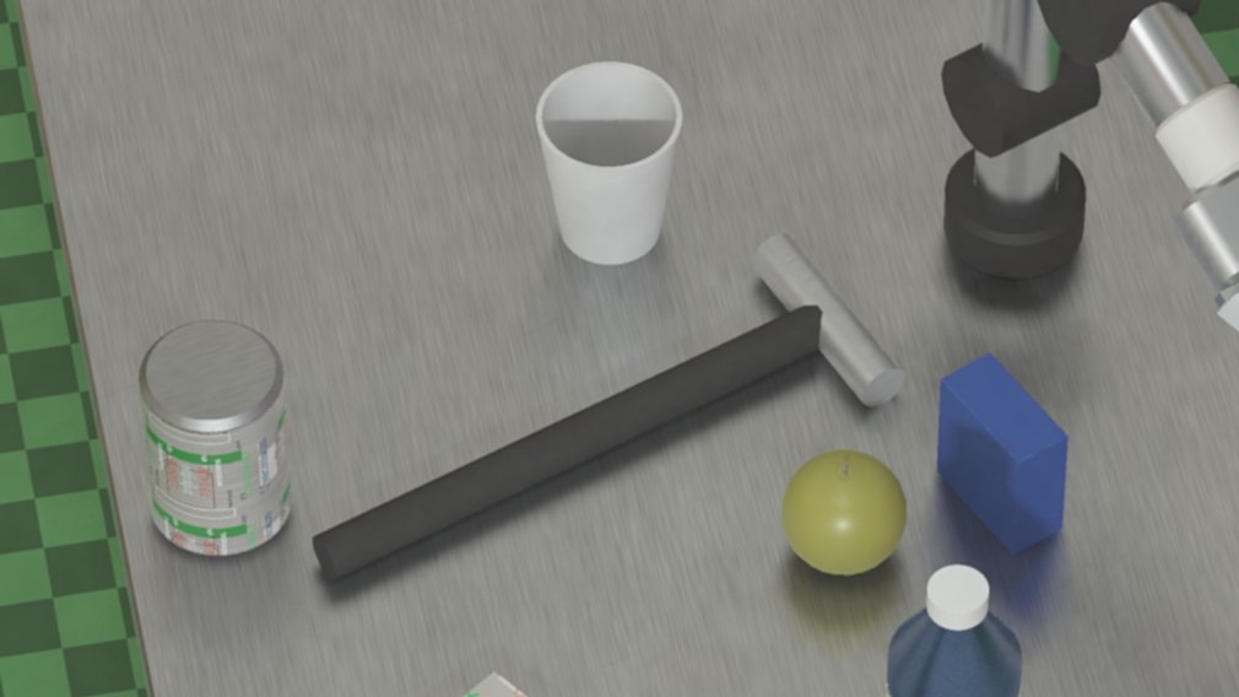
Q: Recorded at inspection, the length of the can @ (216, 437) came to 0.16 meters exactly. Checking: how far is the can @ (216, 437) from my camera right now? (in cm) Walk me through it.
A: Real span = 16.0 cm (as stated)
Endpoints: (207, 320), (223, 555)
Span in pixels = √((223 − 207)² + (555 − 320)²) = 236 px
Focal length ≈ 7620 px
Depth = focal length × real span ÷ span in pixels = 7620 × 16.0 ÷ 236 = 516.6 cm
